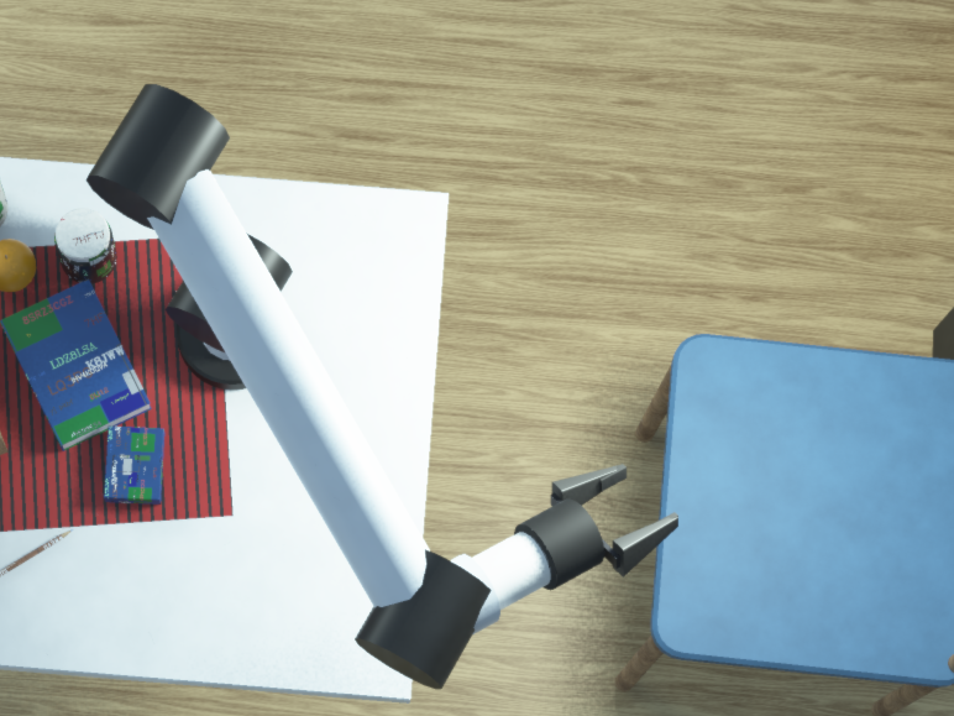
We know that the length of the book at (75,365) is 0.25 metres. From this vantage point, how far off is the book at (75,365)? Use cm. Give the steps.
Physical size ≈ 25.0 cm (from the question)
Endpoints: (44, 300), (107, 429)
Size in pixels = √((107 − 44)² + (429 − 300)²) = 144 px
Focal length ≈ 2570 px
Distance from the camera = focal length × physical size ÷ size in pixels = 2570 × 25.0 ÷ 144 = 446.2 cm
